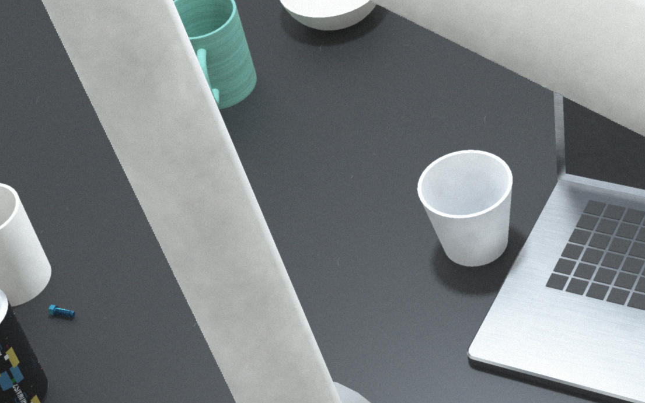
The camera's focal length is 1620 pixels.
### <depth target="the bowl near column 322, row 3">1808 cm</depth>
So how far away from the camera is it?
I think there's been a mix-up: it looks like 1808 millimetres, not 1808 cm.

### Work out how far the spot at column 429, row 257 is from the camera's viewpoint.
about 1513 millimetres

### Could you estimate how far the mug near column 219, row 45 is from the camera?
about 1666 millimetres

